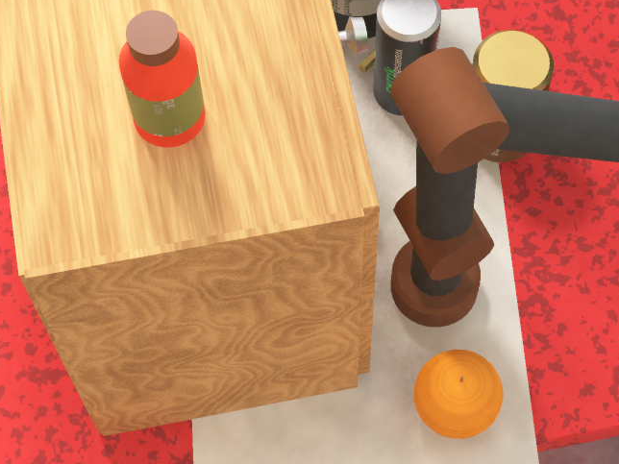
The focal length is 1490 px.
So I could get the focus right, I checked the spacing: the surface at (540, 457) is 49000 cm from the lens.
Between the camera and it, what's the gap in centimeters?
49000 cm can't be right. It looks like about 203.3 cm.
